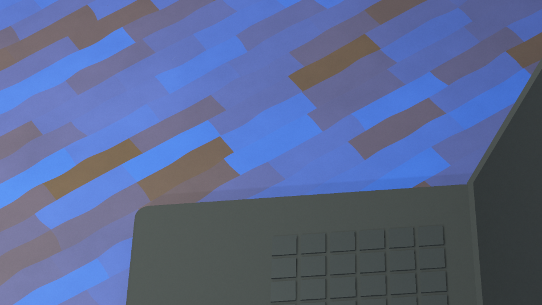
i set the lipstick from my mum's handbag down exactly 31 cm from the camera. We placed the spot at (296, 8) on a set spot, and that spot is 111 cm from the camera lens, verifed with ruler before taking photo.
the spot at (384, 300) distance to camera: 92 cm
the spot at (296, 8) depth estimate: 111 cm
